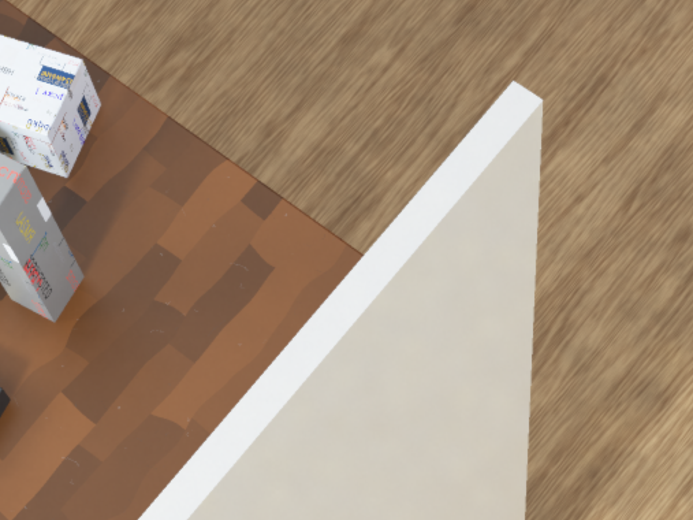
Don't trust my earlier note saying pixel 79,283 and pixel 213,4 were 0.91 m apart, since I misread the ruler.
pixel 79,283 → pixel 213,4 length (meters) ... 1.2
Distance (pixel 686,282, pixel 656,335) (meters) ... 0.08
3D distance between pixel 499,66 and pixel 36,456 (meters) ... 1.28
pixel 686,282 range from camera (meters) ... 2.46
